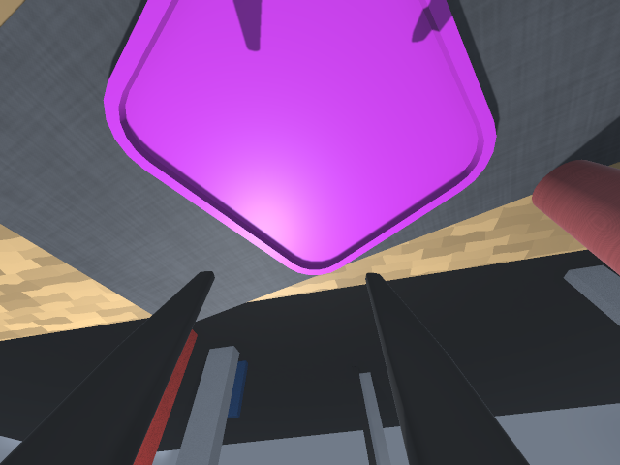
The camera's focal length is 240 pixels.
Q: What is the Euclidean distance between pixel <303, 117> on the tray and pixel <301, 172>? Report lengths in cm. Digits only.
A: 3.9
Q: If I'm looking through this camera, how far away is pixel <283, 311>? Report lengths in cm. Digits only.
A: 159.4
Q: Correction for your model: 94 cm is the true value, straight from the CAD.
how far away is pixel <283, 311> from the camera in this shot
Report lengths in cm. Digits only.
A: 94
